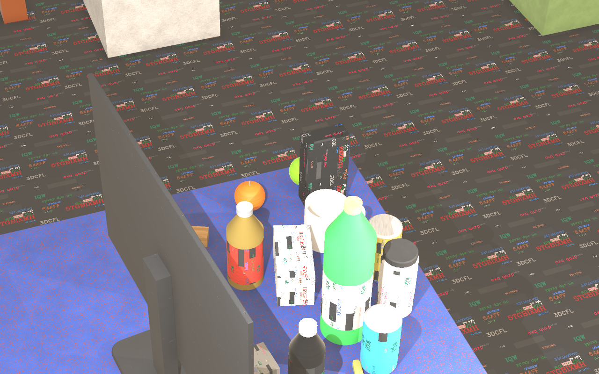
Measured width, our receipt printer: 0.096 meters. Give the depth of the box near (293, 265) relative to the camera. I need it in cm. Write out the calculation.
Actual size ~ 7.3 cm
Edge pixels: (274, 266), (313, 263)
Size in pixels = sqrt((313 - 274)**2 + (266 - 263)**2) = 39 px
Focal length ~ 1130 px
Distance = focal length * actual size / size in pixels = 1130 * 7.3 / 39 = 211.5 cm
